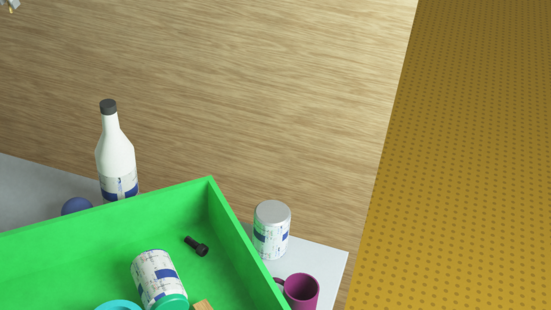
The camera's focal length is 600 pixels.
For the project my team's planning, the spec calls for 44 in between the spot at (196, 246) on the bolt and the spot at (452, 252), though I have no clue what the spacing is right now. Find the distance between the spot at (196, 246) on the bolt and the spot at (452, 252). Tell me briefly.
Straight line: 50.7 in.

